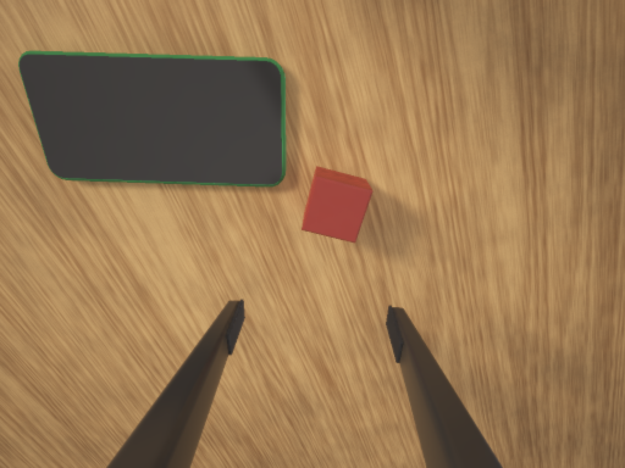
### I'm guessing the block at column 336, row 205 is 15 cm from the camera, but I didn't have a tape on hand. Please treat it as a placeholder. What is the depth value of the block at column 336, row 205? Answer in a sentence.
Measured from the camera, the block at column 336, row 205 is 18 cm away.

